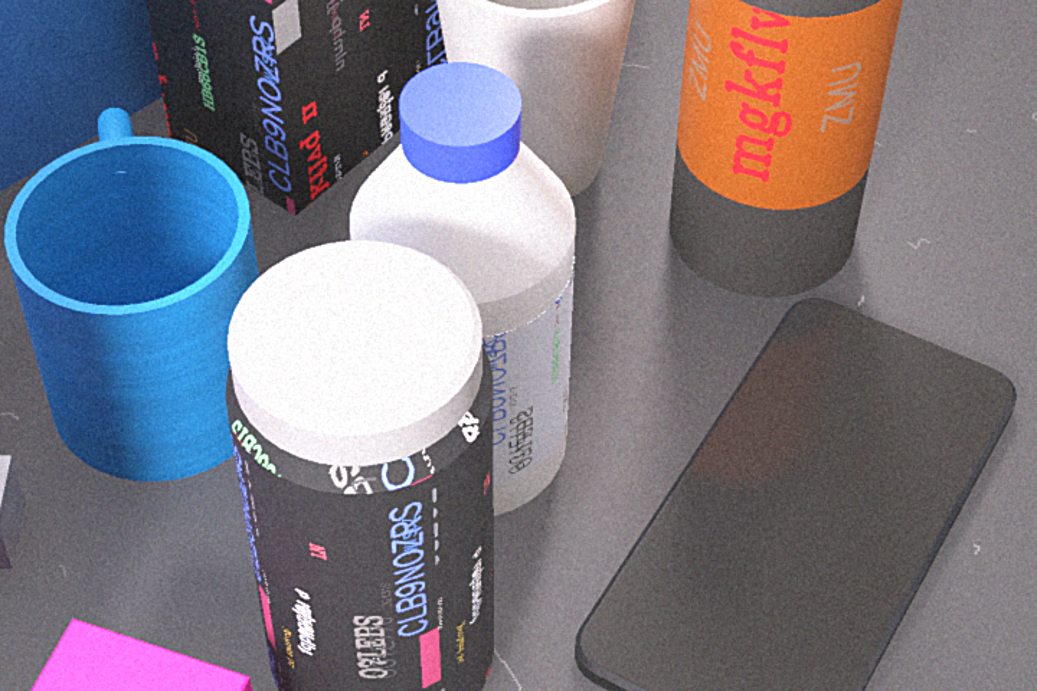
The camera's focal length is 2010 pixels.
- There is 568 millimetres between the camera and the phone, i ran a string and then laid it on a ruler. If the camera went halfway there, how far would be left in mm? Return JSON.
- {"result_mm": 284}
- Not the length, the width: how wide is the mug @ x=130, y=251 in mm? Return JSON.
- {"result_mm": 65}
